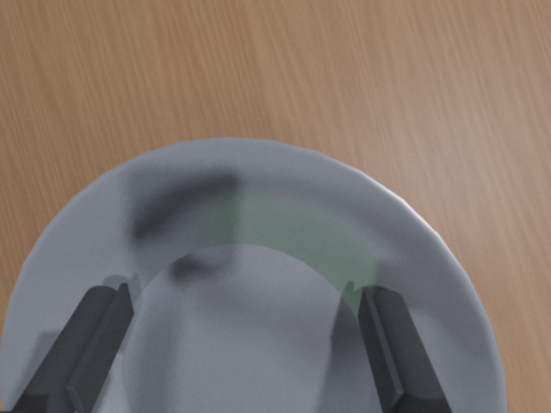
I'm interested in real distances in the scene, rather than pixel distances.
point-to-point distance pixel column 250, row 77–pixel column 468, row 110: 88 mm.
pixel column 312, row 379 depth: 149 mm.
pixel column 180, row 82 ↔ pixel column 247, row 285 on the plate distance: 92 mm.
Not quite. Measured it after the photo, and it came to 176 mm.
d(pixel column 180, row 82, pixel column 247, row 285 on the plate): 176 mm.
